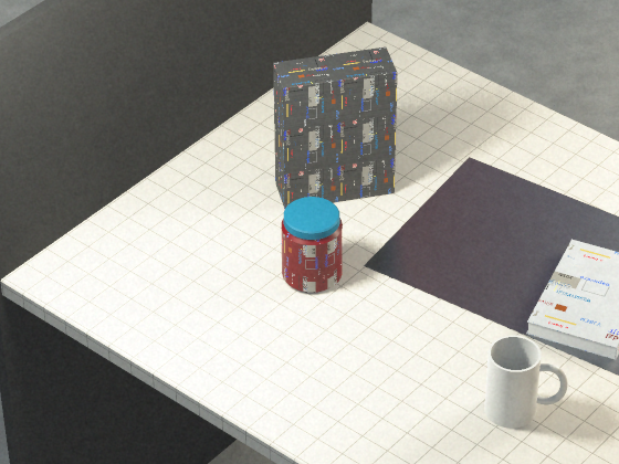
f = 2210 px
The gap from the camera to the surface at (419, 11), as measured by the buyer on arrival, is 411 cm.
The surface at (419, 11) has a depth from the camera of 411 cm.
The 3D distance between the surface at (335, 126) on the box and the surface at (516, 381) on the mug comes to 44 cm.
